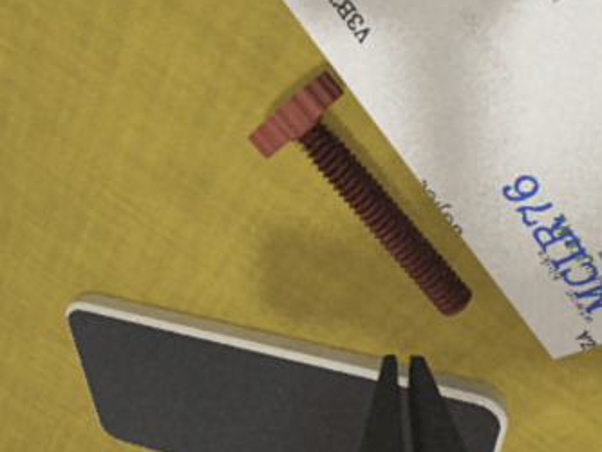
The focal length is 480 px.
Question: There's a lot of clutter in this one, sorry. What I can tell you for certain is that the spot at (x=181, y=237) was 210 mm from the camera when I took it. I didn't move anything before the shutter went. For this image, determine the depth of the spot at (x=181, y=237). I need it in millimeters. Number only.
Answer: 210

